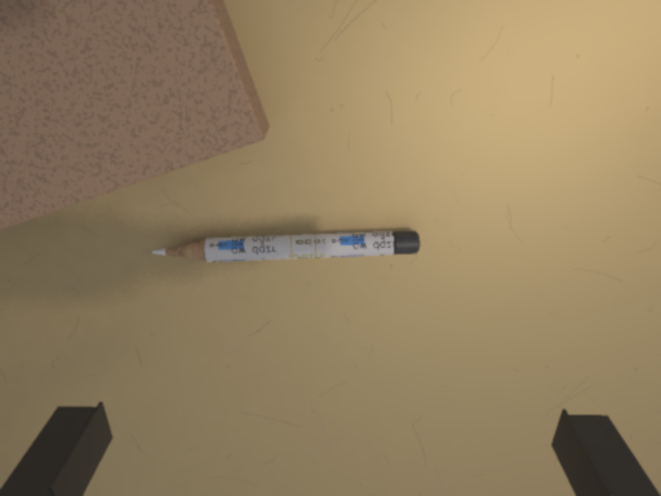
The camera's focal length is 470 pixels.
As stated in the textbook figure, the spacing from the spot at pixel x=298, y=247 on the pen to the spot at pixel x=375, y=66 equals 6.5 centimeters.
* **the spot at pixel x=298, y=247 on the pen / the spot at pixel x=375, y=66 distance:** 6.5 centimeters.
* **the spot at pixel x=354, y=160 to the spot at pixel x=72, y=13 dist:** 9 centimeters.
